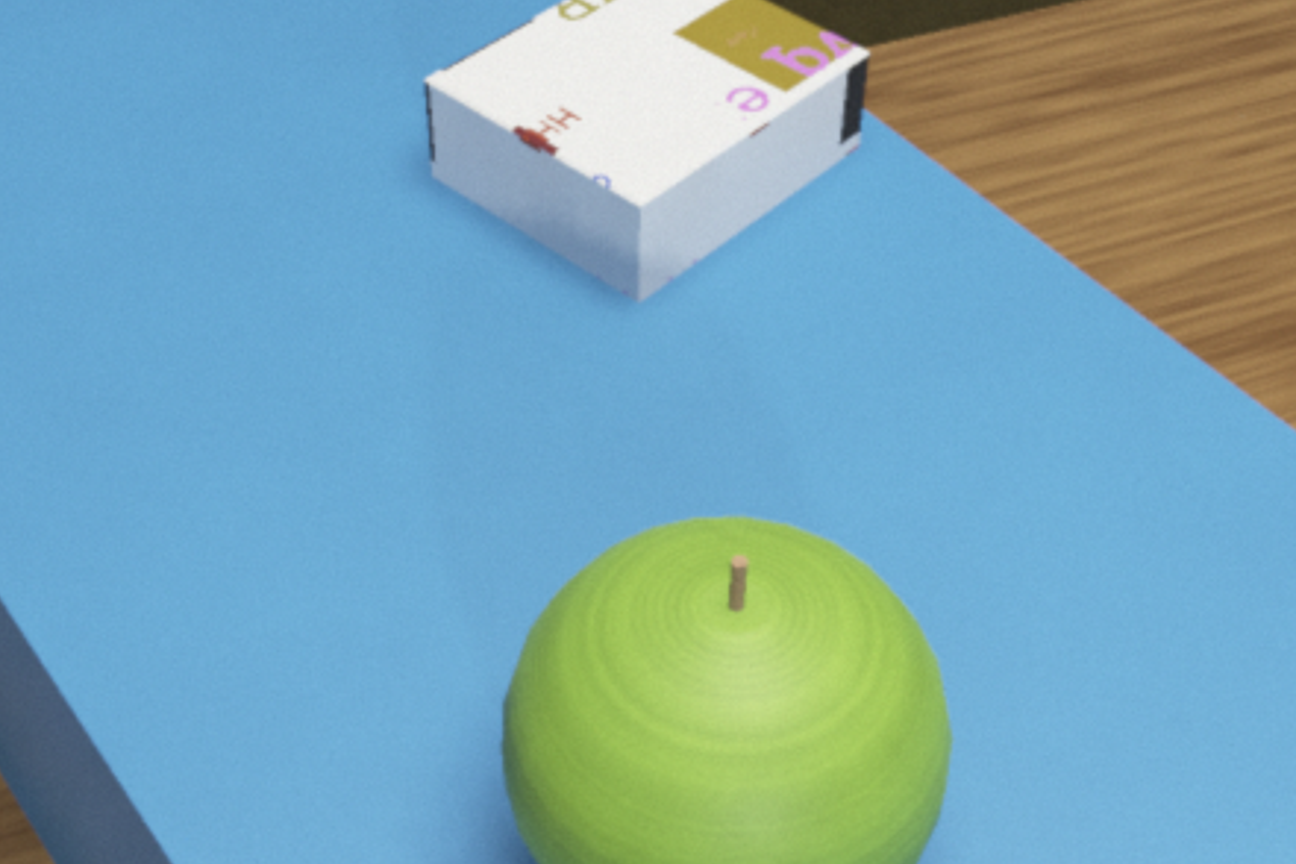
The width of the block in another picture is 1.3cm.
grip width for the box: 8.8cm
